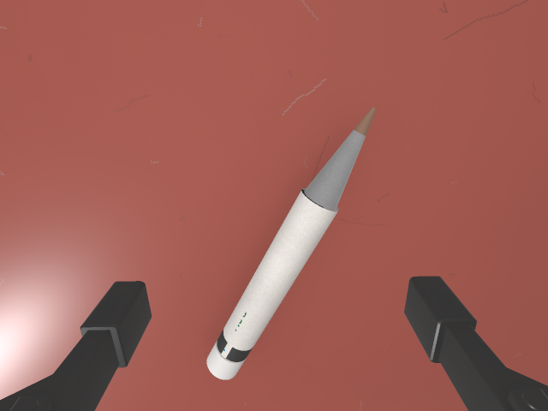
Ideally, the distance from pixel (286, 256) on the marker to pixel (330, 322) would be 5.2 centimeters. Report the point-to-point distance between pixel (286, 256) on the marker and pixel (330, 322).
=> about 6.1 centimeters
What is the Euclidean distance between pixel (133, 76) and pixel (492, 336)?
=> about 22.1 centimeters
